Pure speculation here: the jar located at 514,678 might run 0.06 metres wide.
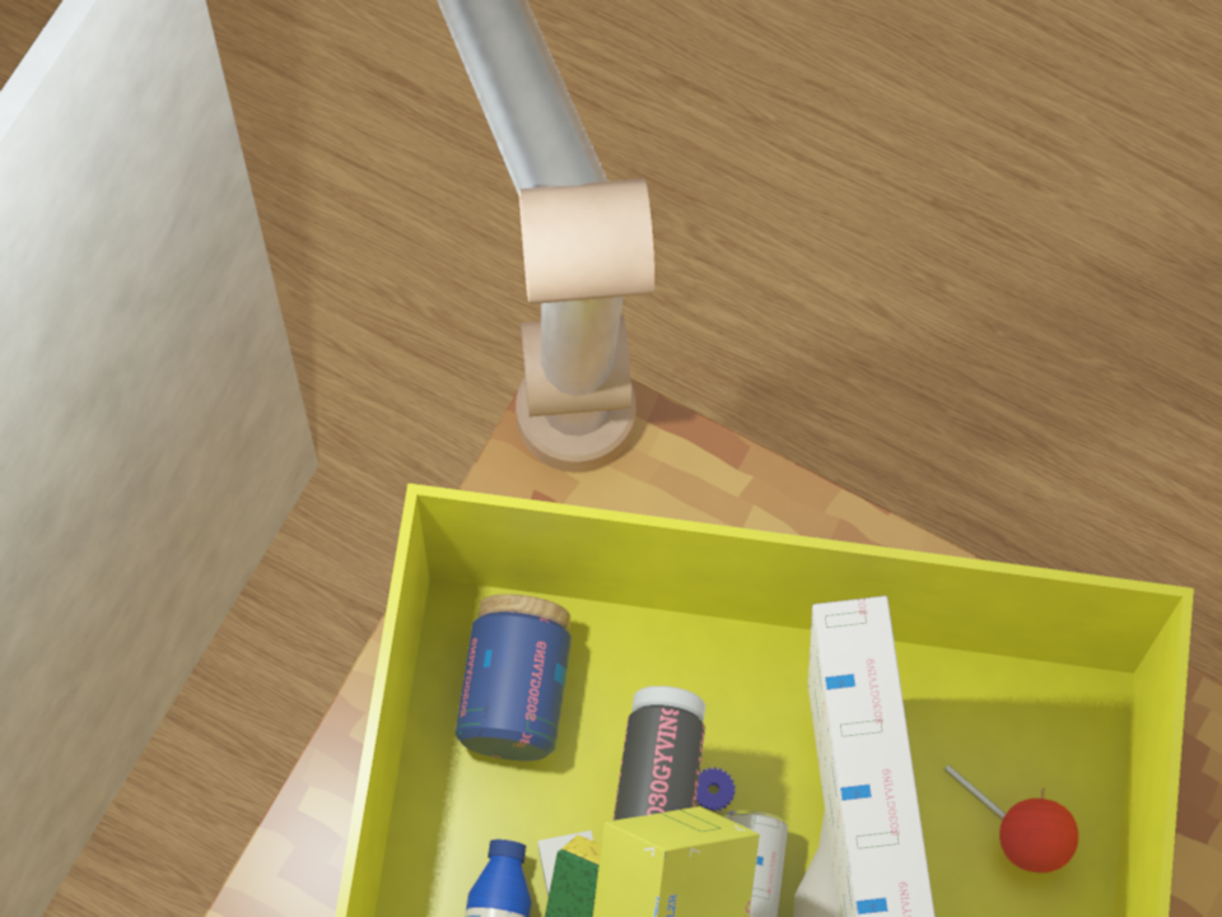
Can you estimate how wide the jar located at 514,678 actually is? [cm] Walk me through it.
Distance ≈ 243.3 cm
Edges: (465, 670), (564, 684)
Apparent span = √((564 - 465)² + (684 - 670)²) = 100 px
Focal length ≈ 3050 px
True span = distance × apparent span / focal length = 243.3 × 100 / 3050 = 8.0 cm
